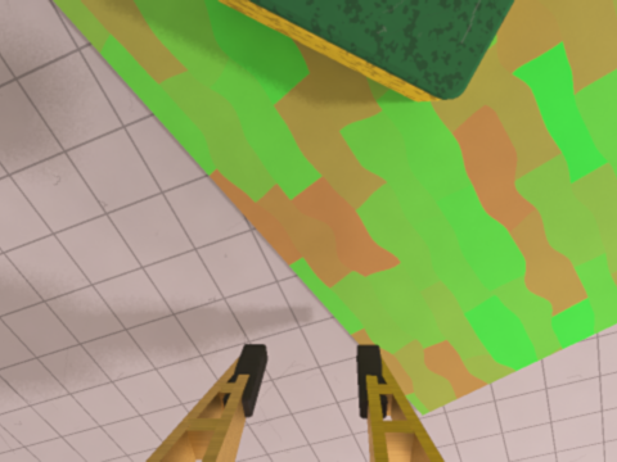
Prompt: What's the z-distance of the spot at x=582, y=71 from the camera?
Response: About 8 cm.

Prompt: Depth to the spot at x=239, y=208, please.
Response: About 11 cm.

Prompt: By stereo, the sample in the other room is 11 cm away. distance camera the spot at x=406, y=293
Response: About 11 cm.

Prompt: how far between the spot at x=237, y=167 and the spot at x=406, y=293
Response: About 8 cm.

